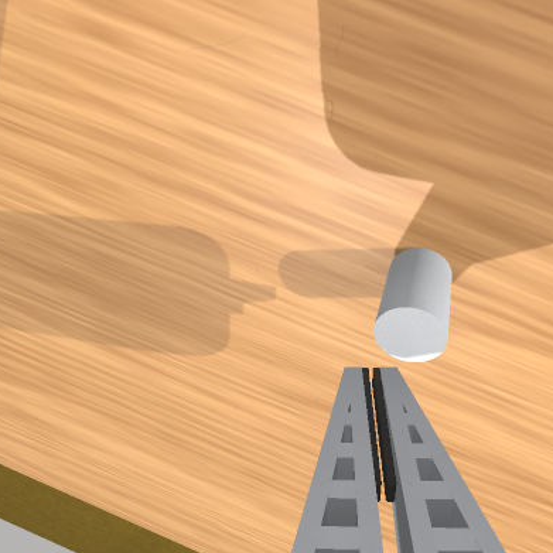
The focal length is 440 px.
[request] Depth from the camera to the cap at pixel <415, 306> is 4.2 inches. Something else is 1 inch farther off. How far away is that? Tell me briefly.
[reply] Going by the figure you gave, it's 5.2 inches.
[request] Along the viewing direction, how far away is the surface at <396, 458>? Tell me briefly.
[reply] The surface at <396, 458> has a depth from the camera of 3.2 inches.
